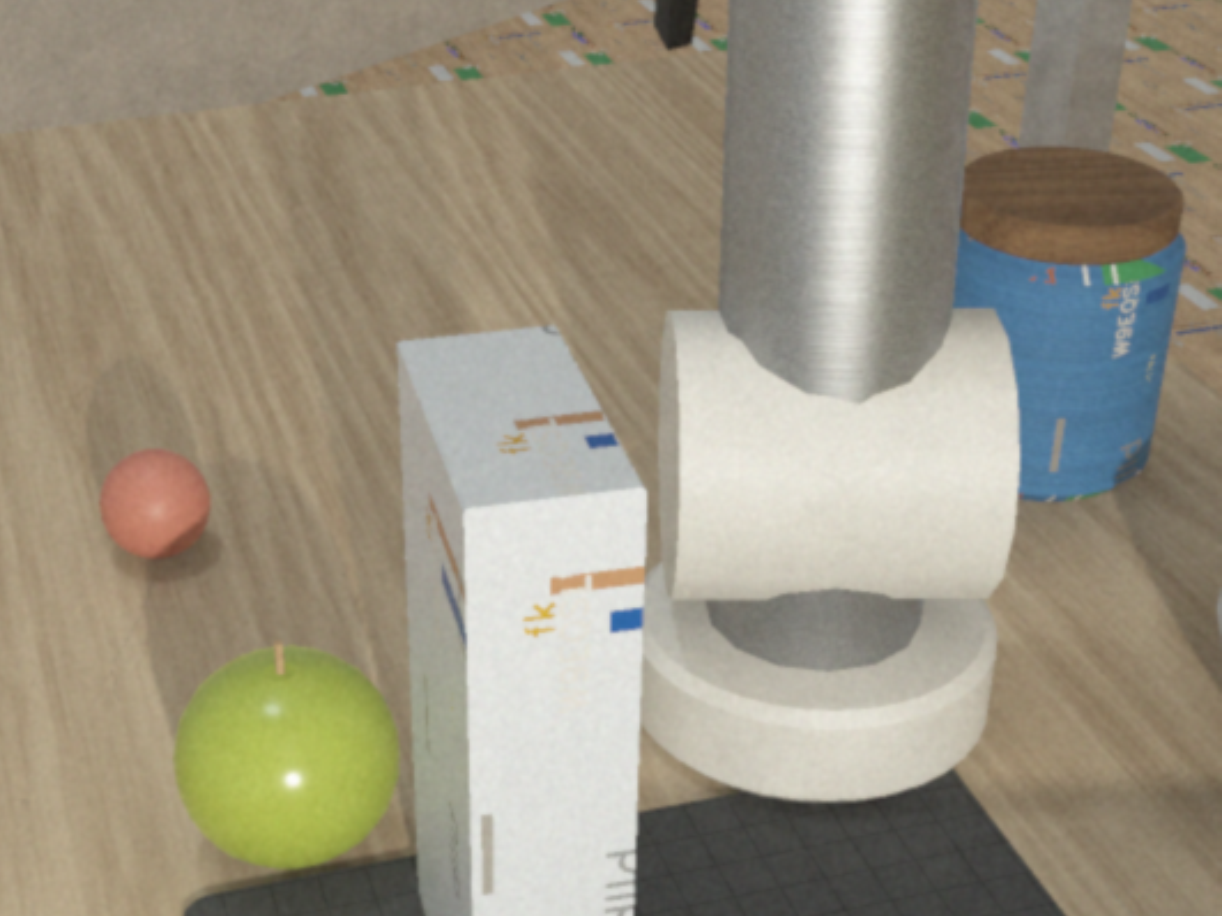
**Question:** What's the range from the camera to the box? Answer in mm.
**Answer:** 466 mm

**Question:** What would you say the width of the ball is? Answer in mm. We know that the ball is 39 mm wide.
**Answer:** 39 mm

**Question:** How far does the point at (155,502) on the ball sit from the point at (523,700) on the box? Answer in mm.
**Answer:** 304 mm

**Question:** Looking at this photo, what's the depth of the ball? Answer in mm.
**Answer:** 740 mm

